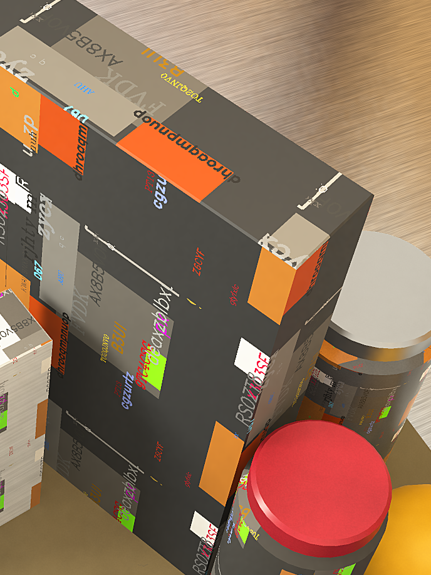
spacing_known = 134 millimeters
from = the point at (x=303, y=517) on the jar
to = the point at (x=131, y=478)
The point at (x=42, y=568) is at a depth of 707 millimeters.
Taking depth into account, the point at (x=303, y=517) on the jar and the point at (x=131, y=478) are 134 millimeters apart.
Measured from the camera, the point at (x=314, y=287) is 540 millimeters away.
